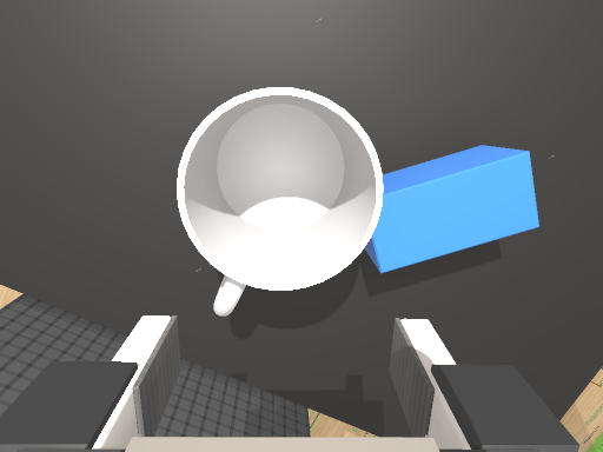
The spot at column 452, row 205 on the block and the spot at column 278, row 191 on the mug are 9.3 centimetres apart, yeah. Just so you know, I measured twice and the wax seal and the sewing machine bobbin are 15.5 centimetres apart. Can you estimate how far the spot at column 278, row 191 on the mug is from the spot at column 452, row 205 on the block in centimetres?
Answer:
9.3 centimetres.
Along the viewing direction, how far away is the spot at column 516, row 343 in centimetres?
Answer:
26.2 centimetres.
